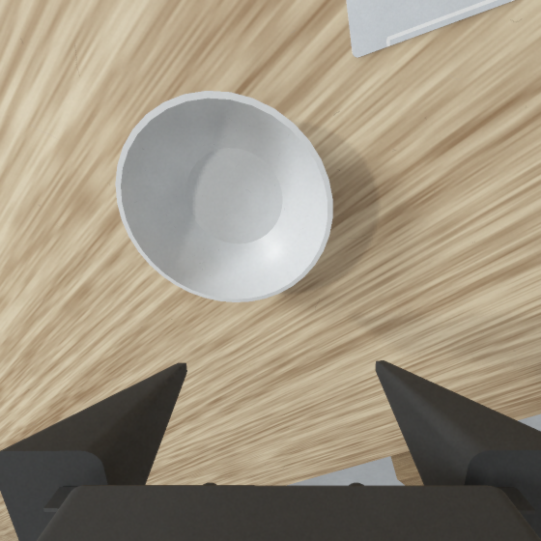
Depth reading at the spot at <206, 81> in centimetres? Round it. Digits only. 16
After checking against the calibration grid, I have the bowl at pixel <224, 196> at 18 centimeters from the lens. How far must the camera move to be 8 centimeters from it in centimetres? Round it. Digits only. 10
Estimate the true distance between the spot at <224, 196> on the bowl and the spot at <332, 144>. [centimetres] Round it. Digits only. 7
